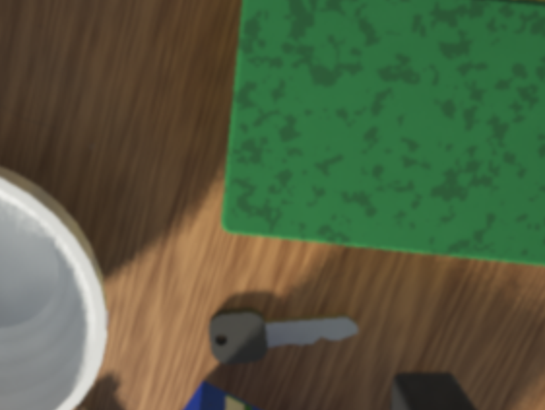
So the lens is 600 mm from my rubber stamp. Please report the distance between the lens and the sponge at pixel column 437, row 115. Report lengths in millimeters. approx. 166 mm
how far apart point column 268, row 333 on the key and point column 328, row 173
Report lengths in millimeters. approx. 75 mm
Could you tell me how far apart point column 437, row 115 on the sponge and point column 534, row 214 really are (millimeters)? approx. 35 mm
